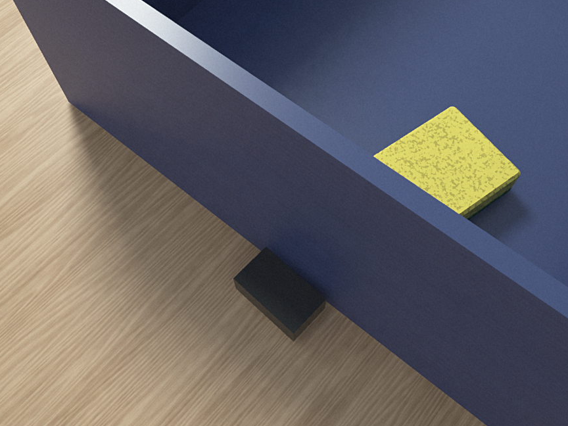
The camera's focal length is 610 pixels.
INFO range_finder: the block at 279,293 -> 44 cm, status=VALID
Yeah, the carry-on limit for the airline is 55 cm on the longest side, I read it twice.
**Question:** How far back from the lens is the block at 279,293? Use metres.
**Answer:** 0.44 m, going by the figure you gave.

